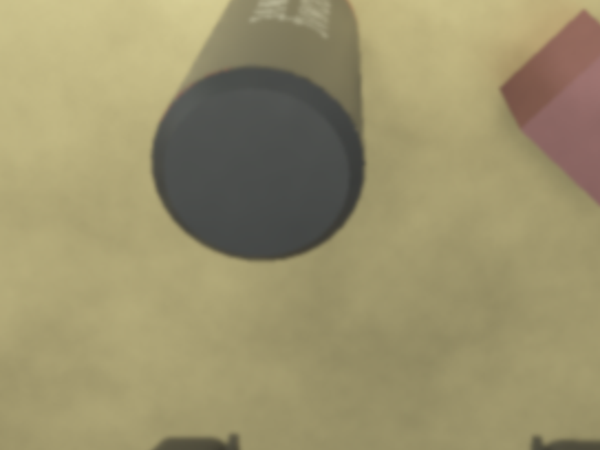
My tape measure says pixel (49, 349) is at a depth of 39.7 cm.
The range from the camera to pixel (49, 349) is 39.7 cm.
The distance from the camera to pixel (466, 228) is 35.5 cm.
